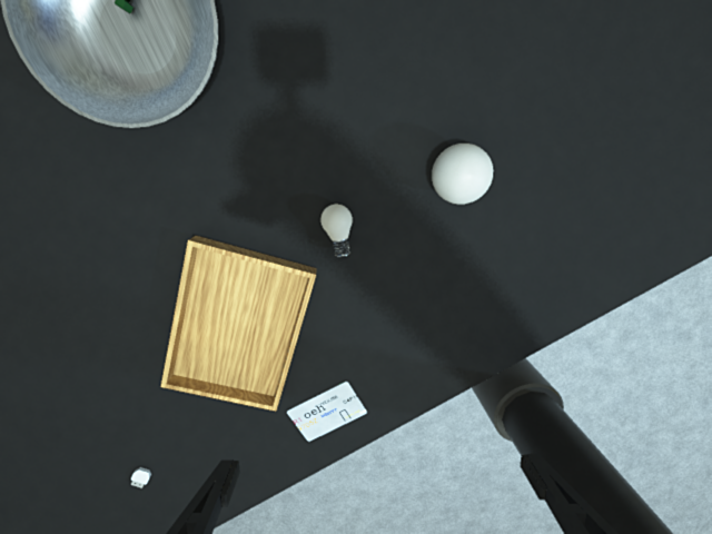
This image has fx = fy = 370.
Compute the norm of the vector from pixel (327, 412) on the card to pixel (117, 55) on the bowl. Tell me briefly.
My estimate is 432 millimetres.
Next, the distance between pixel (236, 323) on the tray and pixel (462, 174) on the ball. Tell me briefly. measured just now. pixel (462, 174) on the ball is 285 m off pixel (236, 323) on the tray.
That 285 m doesn't fit this picture. I'd estimate 285 millimetres.
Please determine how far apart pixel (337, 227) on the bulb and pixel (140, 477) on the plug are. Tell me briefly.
Around 410 millimetres, point to point.
